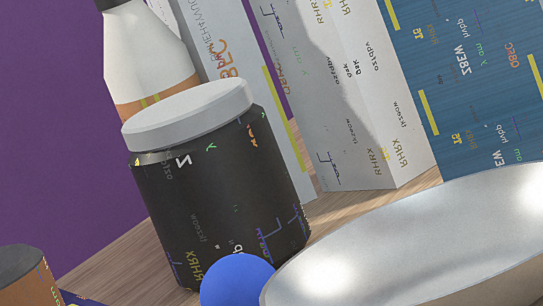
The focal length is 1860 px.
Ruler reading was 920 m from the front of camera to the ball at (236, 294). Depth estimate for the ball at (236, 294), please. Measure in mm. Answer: It looks closer to 920 millimetres, so I'd double-check that 920 m.
